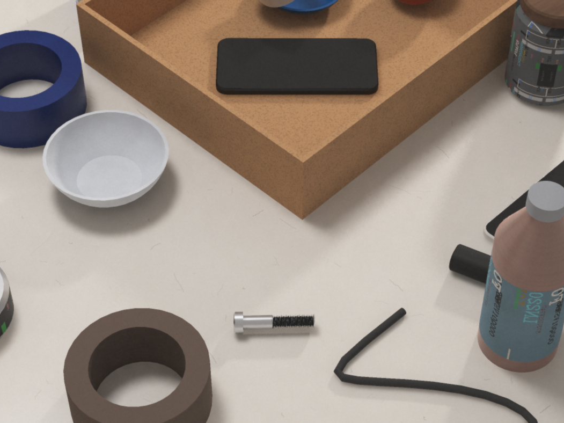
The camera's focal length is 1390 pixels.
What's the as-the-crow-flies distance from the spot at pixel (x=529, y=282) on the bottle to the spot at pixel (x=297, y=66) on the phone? 41.1 cm
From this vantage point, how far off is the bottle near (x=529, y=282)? 105.1 cm
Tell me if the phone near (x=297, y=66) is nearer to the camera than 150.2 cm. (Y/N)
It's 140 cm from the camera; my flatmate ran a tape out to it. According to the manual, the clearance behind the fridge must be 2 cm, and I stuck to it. Y
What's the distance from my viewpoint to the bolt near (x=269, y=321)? 118.4 cm
